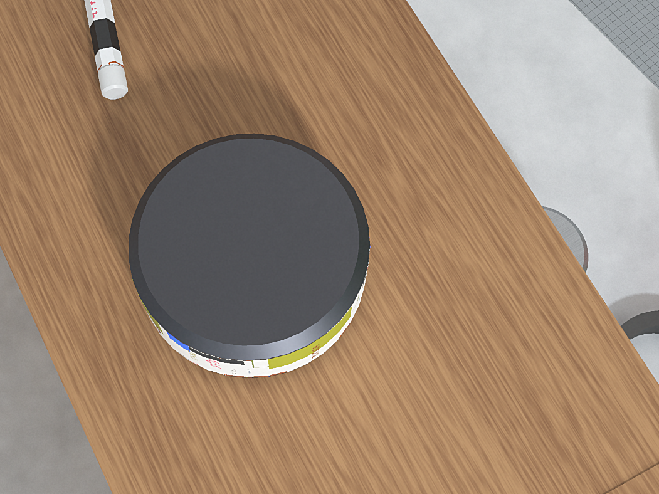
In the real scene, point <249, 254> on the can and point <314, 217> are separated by 3 cm, point to point.
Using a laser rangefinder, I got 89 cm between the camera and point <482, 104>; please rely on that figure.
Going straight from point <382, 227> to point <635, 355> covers 10 cm.
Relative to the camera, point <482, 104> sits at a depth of 89 cm.
